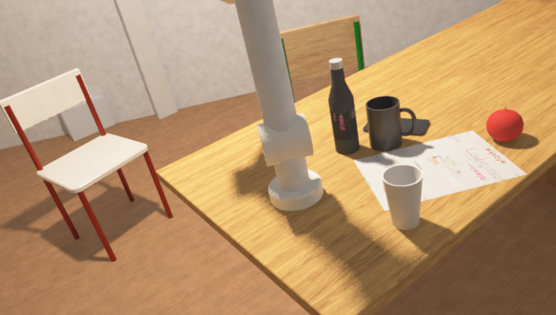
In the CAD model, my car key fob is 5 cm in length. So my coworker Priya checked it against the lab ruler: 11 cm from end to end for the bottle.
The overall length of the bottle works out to 11 cm.
